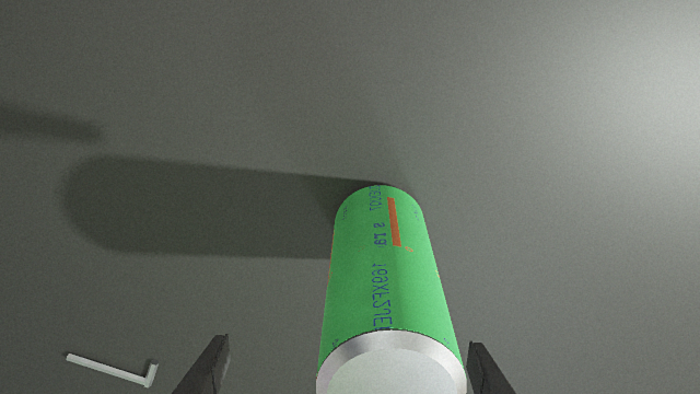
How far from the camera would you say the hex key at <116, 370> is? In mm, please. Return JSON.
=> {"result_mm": 333}
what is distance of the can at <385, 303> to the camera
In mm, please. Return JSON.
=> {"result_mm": 169}
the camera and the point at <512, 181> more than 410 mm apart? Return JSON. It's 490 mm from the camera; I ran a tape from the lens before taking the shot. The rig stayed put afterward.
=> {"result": true}
